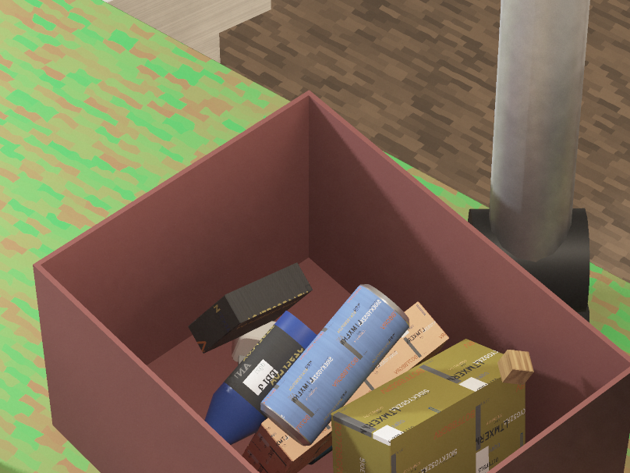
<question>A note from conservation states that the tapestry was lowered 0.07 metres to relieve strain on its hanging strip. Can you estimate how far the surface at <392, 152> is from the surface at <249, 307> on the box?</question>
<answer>1.44 metres.</answer>
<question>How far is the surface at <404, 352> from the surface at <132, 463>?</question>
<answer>0.25 metres.</answer>
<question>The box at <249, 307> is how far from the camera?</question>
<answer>2.26 metres.</answer>
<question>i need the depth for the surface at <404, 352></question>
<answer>2.22 metres.</answer>
